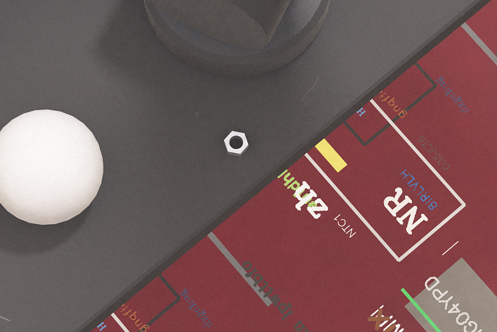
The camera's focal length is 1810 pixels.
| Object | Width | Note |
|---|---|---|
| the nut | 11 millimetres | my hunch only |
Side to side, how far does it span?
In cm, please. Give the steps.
Distance from the camera ≈ 107.7 cm
Edge pixels: (225, 147), (246, 140)
Apparent size = √((246 - 225)² + (147 - 140)²) = 22 px
Actual size = distance from the camera · apparent size / focal length = 107.7 · 22 / 1810 = 1.3 cm
